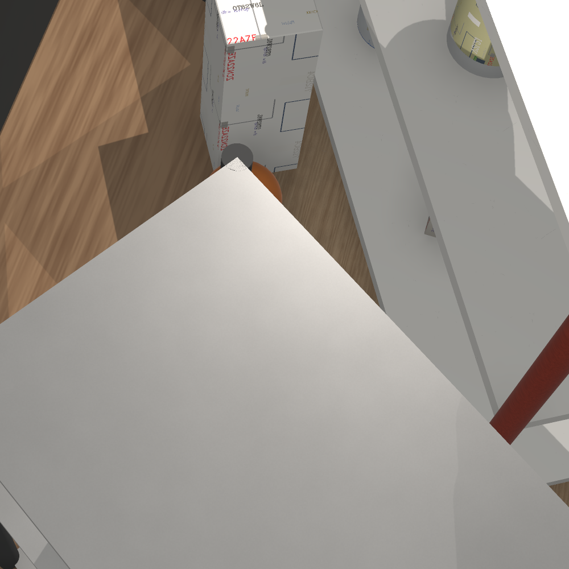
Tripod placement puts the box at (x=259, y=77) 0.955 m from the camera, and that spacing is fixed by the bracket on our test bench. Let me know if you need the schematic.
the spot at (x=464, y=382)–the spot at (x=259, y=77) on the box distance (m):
0.292
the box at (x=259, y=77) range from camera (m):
0.955
